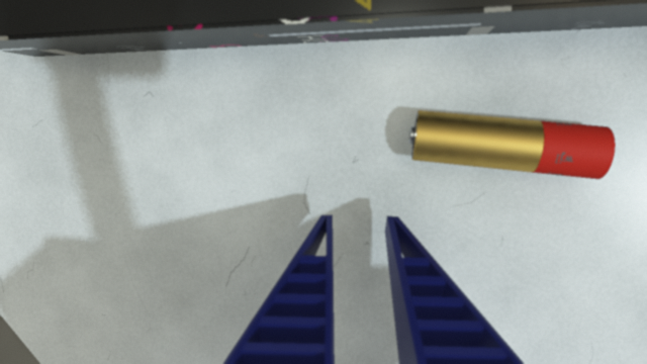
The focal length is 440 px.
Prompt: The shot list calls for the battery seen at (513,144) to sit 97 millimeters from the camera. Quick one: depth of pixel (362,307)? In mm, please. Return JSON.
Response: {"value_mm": 144}

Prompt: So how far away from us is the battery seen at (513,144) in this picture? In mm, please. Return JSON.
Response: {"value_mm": 116}

